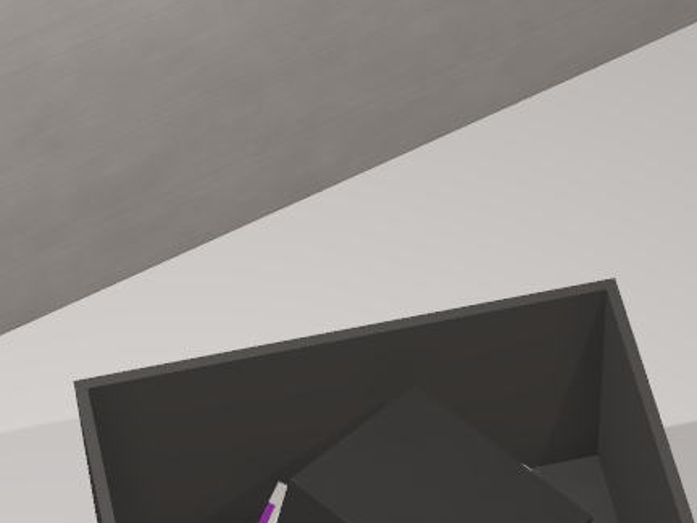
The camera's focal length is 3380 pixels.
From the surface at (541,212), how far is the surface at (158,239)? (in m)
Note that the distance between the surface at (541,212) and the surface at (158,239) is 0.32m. 0.32m
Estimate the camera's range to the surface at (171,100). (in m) 2.7m
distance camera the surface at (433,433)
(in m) 2.43m
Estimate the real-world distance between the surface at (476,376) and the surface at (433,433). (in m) 0.1m
